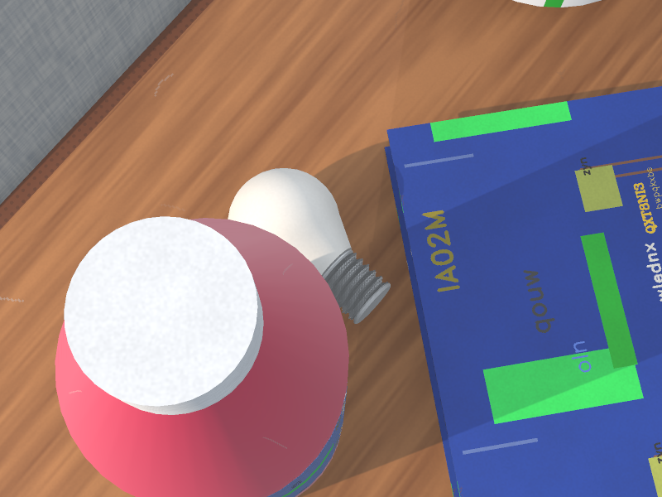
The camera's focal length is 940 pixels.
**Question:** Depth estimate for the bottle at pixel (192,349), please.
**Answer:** ~14.3 cm

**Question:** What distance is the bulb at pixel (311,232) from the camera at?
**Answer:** ~27.9 cm

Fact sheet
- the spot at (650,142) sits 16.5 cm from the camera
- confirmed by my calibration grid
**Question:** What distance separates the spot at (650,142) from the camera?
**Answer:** 16.5 cm

